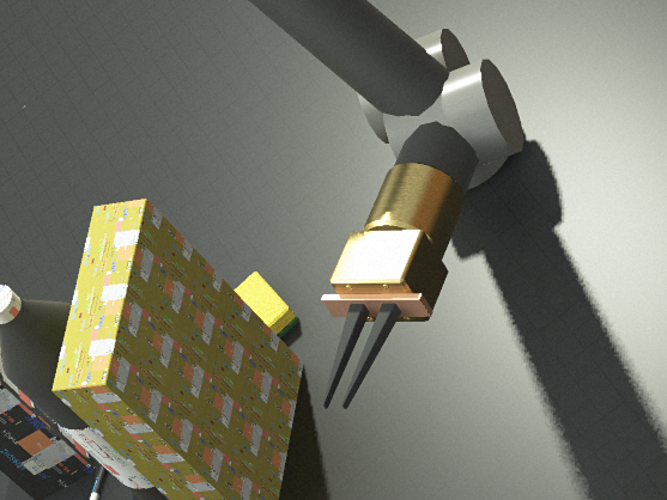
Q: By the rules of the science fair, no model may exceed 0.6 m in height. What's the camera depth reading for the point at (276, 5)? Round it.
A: The point at (276, 5) sits about 2.5 m away.
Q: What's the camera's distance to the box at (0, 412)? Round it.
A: Estimated at 2.8 m.
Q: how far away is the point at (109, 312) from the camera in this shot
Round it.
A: I'd say 2.6 m.
